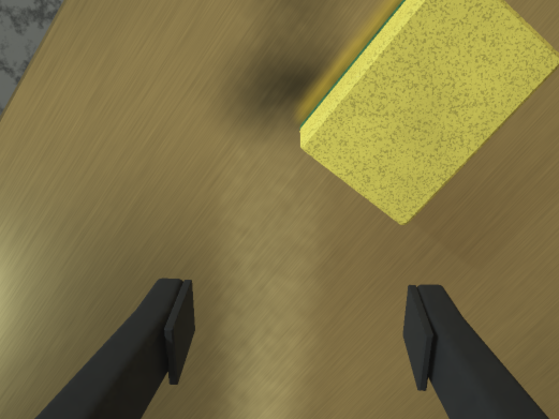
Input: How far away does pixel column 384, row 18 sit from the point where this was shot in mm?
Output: 255
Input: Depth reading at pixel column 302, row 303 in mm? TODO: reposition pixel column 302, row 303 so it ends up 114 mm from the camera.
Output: 319
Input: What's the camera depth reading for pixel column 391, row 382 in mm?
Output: 340
